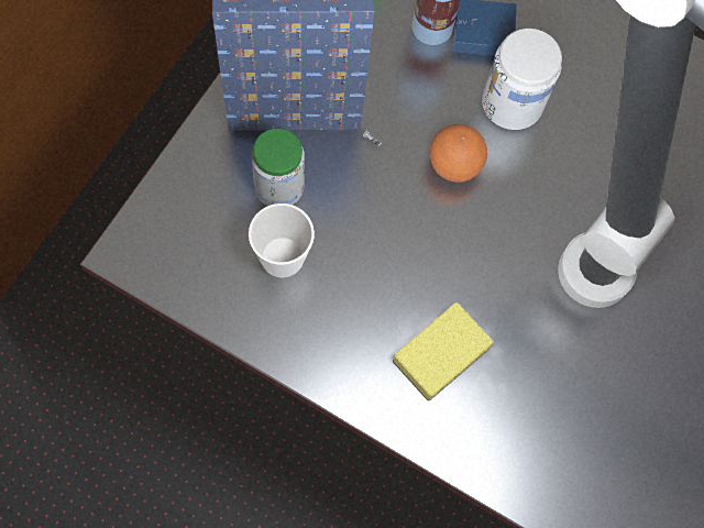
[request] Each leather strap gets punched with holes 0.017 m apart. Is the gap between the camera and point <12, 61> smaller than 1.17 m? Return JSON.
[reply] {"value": false}
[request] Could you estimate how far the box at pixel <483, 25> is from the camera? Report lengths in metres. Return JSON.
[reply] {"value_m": 1.6}
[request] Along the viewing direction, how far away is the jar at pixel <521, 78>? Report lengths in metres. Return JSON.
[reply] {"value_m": 1.45}
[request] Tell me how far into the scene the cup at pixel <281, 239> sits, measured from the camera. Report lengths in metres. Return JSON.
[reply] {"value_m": 1.5}
